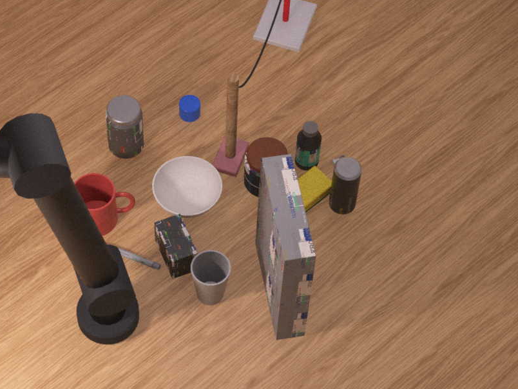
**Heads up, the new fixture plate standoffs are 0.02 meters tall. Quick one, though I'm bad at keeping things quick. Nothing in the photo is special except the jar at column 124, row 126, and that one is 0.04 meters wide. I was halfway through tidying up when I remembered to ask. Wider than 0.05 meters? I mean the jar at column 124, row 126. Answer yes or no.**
no

